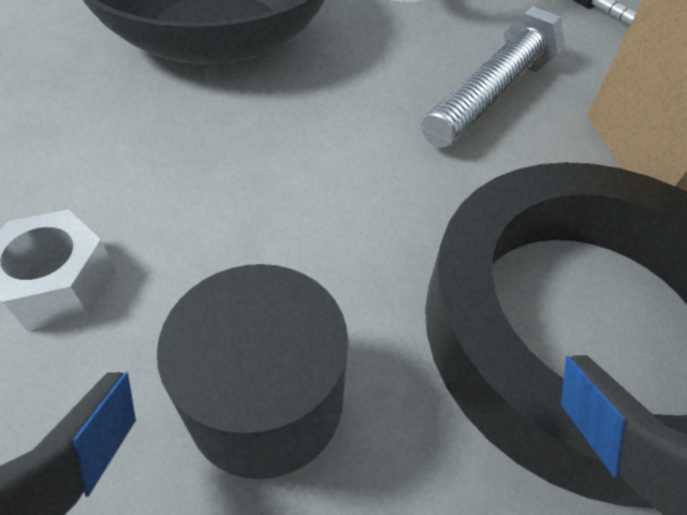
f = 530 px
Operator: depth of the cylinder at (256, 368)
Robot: 123 millimeters.
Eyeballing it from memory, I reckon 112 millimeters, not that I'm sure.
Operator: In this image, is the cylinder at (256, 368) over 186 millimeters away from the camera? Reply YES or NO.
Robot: NO.
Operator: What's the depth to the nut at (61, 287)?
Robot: 156 millimeters.
